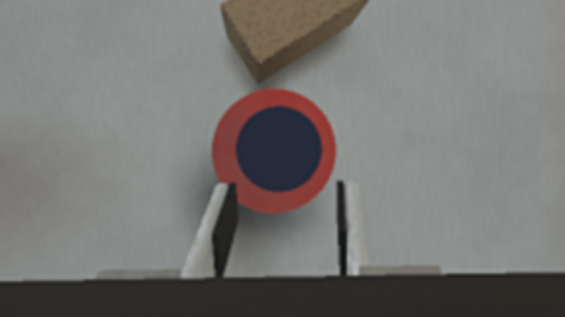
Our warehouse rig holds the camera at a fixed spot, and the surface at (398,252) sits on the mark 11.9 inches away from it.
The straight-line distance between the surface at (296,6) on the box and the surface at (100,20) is 4.3 inches.
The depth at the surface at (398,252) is 11.9 inches.
